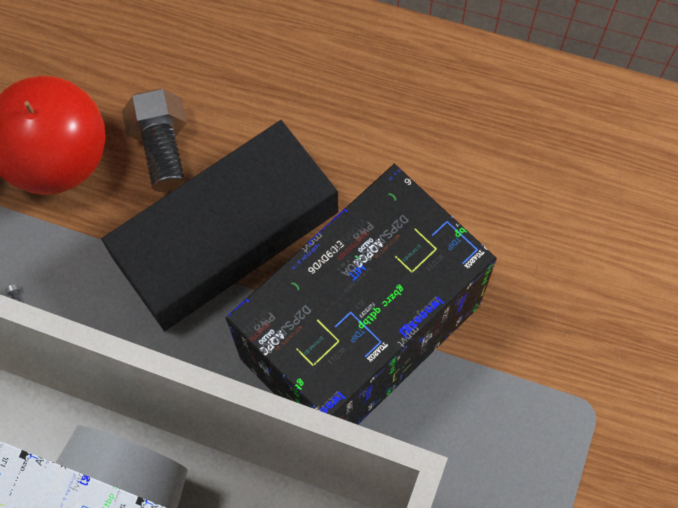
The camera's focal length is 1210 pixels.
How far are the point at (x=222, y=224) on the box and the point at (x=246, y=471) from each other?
135mm
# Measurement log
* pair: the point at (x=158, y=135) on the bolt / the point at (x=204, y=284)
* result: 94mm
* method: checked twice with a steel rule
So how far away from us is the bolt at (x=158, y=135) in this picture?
666mm
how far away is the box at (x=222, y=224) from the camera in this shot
636mm
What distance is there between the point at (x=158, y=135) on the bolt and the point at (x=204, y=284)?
94mm
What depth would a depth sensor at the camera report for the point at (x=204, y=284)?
630mm
